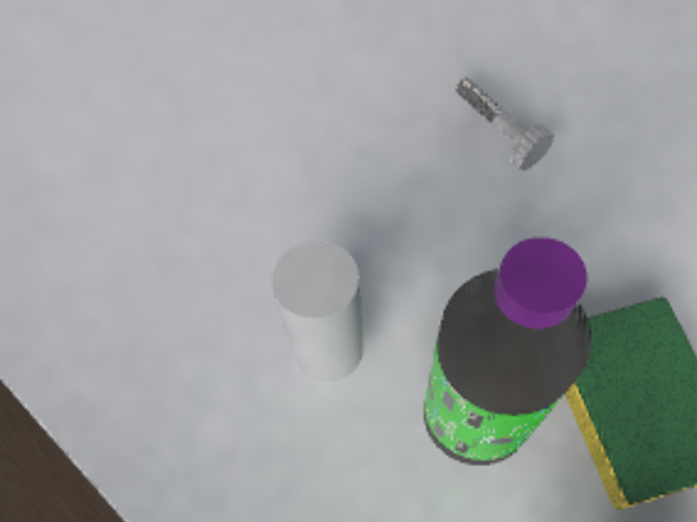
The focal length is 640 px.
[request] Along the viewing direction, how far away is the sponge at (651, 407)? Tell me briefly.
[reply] The distance from the camera to the sponge at (651, 407) is 34 cm.
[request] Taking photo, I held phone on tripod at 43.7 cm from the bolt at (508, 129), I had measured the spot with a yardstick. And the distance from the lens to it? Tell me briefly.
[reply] The range from the camera to the bolt at (508, 129) is 43.7 cm.
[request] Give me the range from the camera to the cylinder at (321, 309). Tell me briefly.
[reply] The distance between the lens and the cylinder at (321, 309) is 30 cm.
